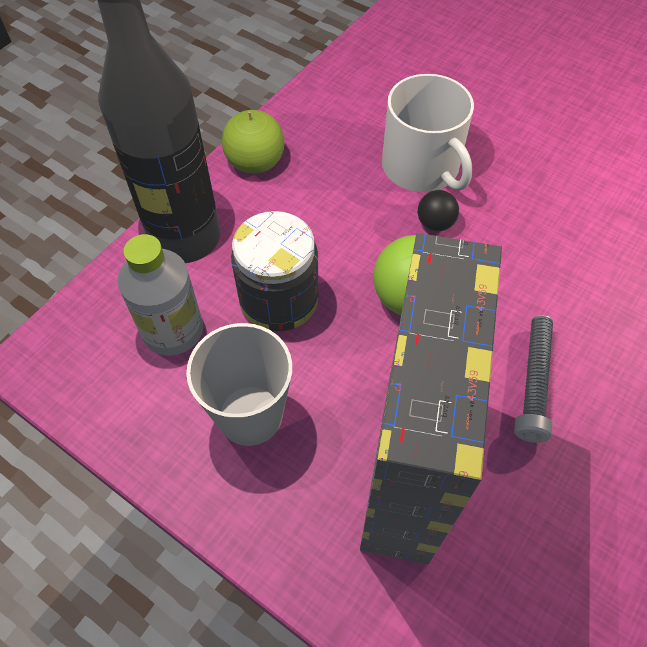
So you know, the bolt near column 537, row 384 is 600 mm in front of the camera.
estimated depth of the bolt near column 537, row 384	600 mm
